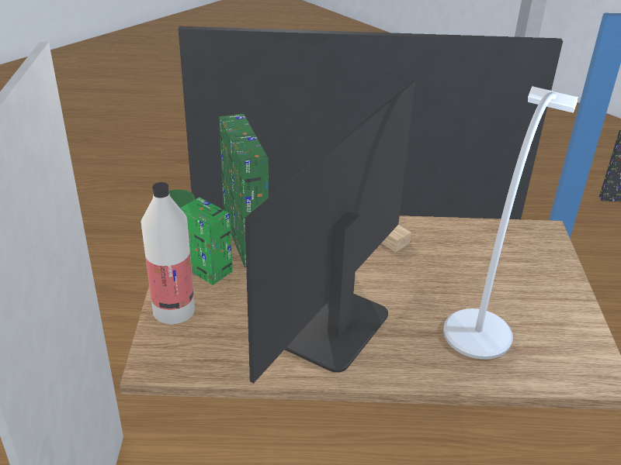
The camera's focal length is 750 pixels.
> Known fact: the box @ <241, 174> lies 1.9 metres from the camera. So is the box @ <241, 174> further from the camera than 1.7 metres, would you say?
yes
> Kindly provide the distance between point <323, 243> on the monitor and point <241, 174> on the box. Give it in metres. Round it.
0.4
